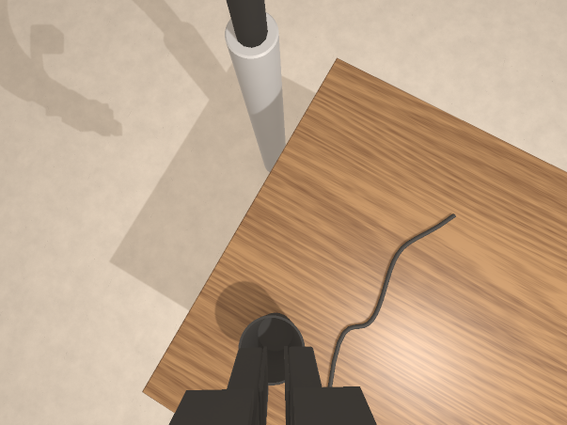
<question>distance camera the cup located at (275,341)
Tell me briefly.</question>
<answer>That's 470mm.</answer>
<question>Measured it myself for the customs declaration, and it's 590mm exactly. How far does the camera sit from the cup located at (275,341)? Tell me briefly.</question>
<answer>590mm from the camera.</answer>
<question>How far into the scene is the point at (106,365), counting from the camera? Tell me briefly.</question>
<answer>1469mm.</answer>
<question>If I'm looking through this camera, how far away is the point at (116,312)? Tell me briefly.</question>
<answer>1501mm from the camera.</answer>
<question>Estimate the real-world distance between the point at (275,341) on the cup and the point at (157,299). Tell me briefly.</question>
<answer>I get 1101mm.</answer>
